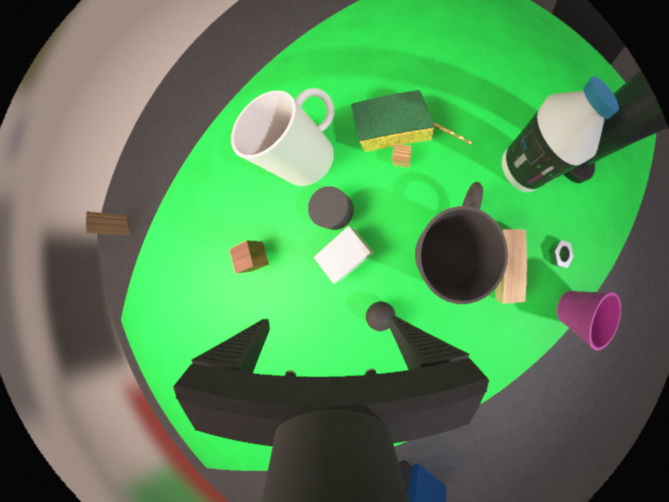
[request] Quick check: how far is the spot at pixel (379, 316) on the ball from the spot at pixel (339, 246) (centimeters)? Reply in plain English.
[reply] Looks like 9 cm.
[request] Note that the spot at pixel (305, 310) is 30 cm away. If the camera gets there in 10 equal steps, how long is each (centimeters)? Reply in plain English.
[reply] It works out to 3 cm.
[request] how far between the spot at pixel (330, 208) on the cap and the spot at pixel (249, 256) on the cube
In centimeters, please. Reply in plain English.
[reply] It comes to 13 cm.
